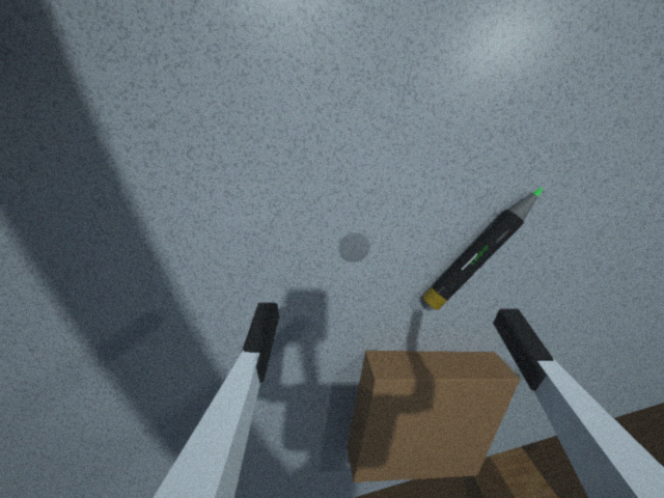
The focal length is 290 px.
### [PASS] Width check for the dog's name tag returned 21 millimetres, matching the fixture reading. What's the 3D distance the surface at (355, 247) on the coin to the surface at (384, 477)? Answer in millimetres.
249 millimetres

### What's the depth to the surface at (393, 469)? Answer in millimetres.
297 millimetres

